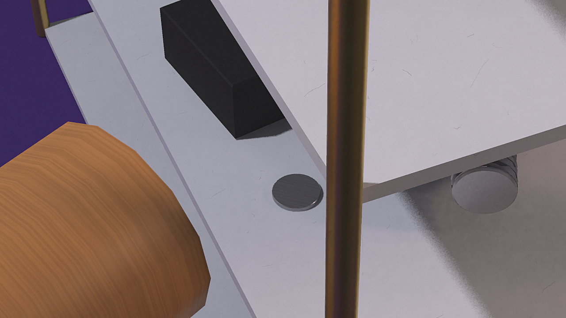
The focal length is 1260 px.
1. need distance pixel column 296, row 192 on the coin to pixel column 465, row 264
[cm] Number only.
7.6
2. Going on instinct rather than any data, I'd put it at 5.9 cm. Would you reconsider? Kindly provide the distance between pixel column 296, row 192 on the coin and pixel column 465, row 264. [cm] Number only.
7.6
